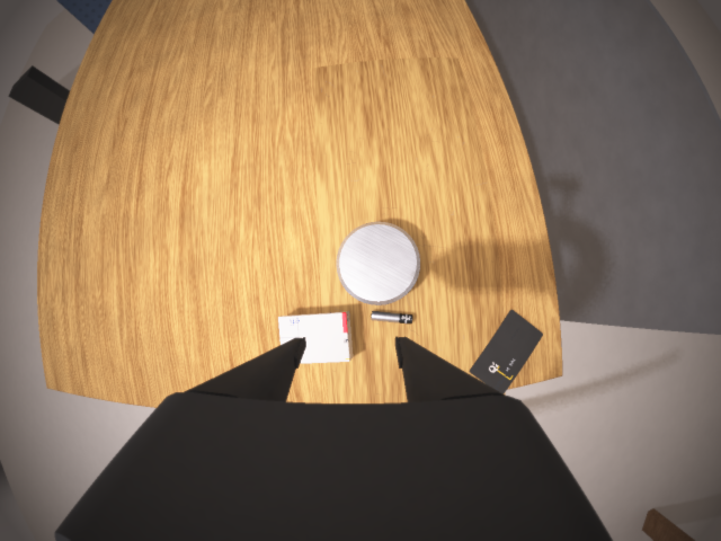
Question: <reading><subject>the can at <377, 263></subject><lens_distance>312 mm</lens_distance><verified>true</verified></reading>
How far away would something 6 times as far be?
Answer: It works out to 1872 mm.

